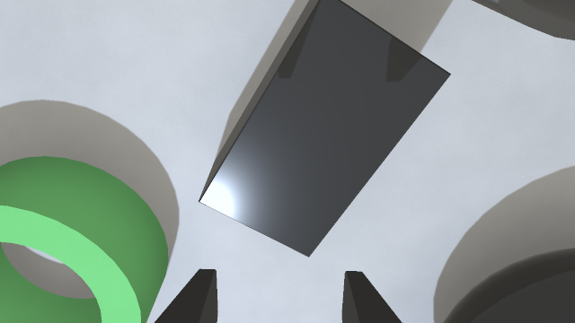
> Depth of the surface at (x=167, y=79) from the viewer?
around 19.8 centimeters
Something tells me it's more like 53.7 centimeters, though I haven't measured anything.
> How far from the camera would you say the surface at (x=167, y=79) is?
around 19.8 centimeters
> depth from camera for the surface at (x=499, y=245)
around 23.6 centimeters
